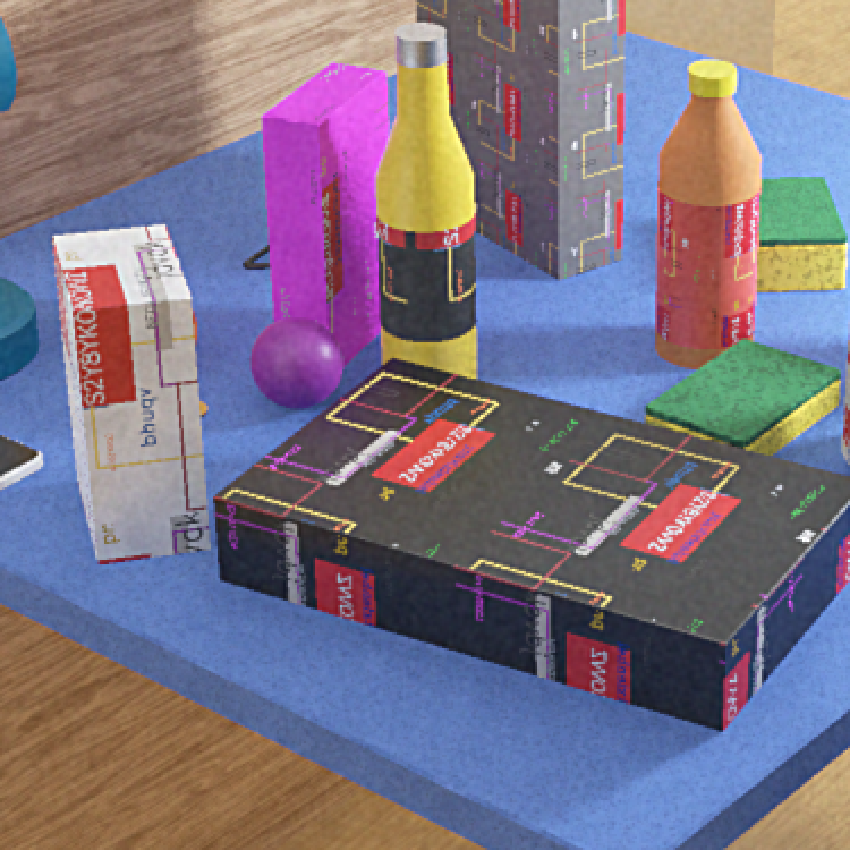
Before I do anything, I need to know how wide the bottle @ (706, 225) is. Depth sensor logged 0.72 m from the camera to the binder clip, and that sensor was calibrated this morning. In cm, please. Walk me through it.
Depth ~ 172.2 cm
Edge pixels: (659, 213), (759, 215)
Apparent span = sqrt((759 - 659)**2 + (215 - 213)**2) = 100 px
Focal length ~ 2740 px
Actual span = depth * apparent span / focal length = 172.2 * 100 / 2740 = 6.3 cm
